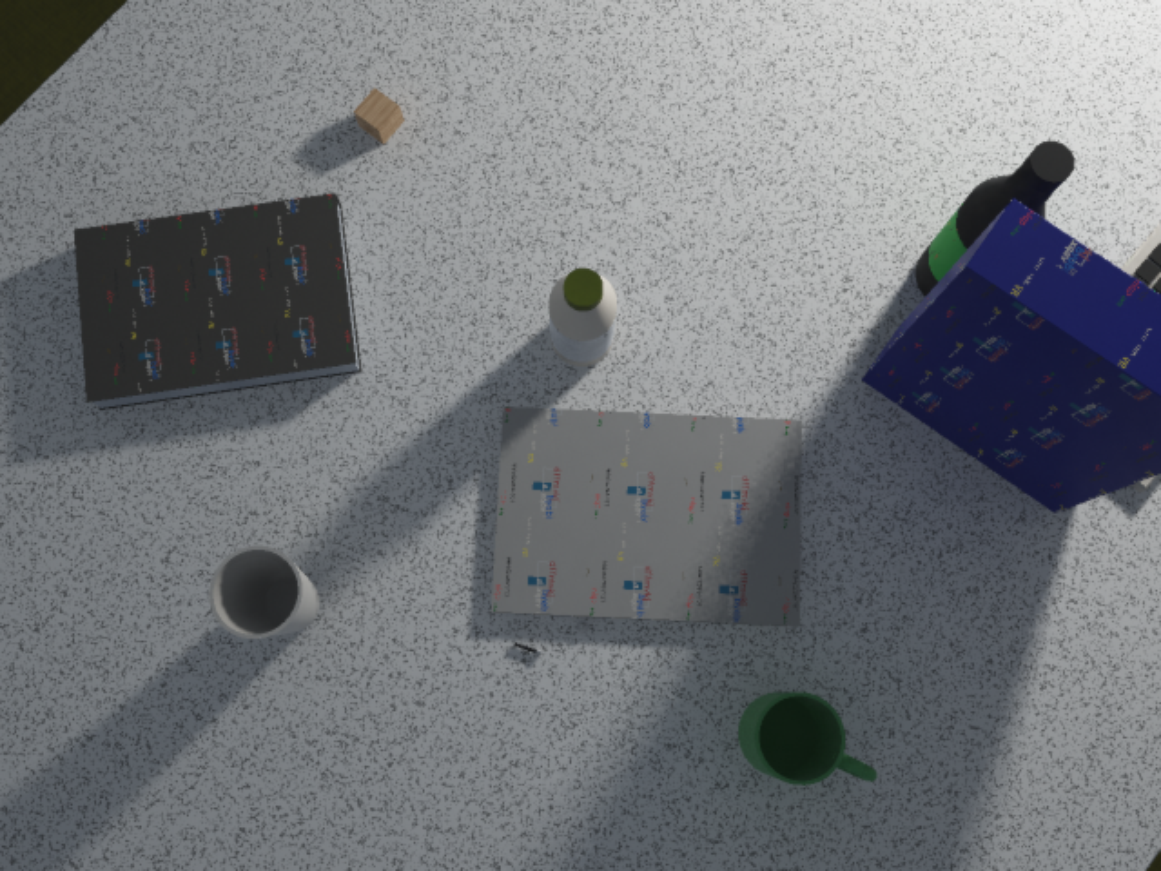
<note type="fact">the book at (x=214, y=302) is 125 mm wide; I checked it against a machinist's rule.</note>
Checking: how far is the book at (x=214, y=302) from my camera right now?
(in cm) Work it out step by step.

Real size ≈ 12.5 cm (your figure)
Edges: (201, 213), (226, 391)
Size in pixels = √((226 − 201)² + (391 − 213)²) = 180 px
Focal length ≈ 1240 px
Depth = focal length × real size / size in pixels = 1240 × 12.5 / 180 = 86.1 cm
